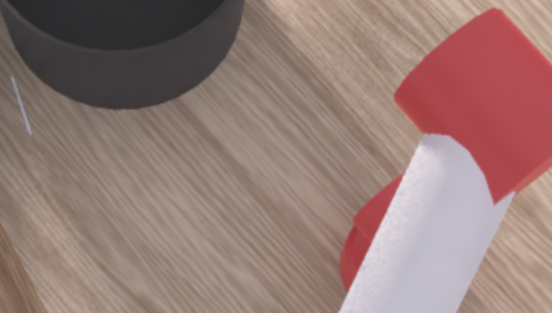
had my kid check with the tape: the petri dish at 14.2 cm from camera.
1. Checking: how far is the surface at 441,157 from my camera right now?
Approximately 45.4 cm.
